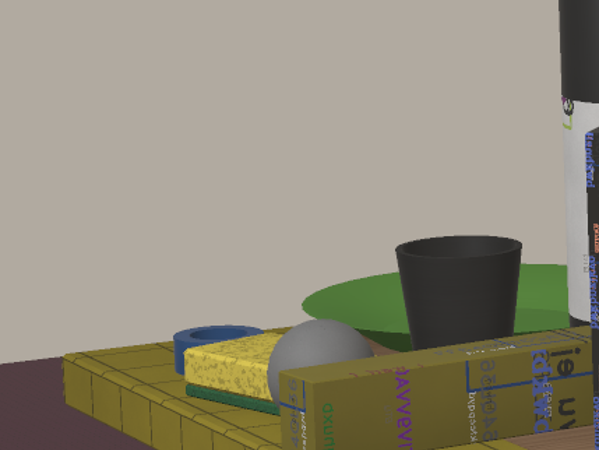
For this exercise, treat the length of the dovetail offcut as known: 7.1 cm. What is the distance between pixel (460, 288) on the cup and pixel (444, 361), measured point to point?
11 cm
